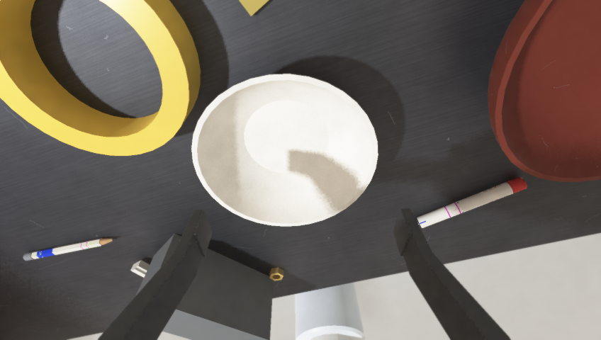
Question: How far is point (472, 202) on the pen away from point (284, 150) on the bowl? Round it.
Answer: About 16 centimeters

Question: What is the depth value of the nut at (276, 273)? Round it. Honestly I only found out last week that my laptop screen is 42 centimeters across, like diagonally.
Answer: About 29 centimeters

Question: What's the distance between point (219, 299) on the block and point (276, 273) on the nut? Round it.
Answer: About 6 centimeters

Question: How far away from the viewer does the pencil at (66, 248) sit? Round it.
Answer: About 25 centimeters

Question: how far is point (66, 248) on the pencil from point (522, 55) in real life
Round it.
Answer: About 38 centimeters

